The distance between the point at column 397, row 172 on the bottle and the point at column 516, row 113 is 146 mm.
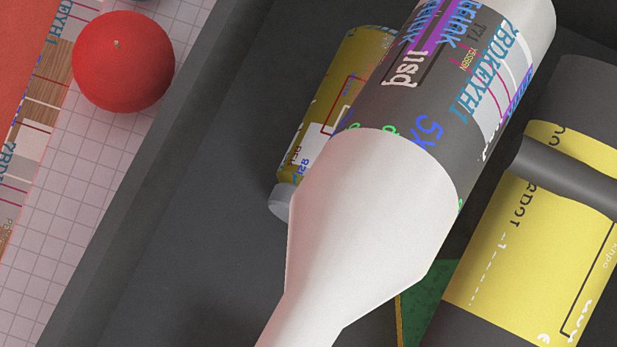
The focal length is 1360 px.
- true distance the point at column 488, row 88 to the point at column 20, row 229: 247 mm
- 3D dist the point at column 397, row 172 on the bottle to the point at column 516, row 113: 146 mm
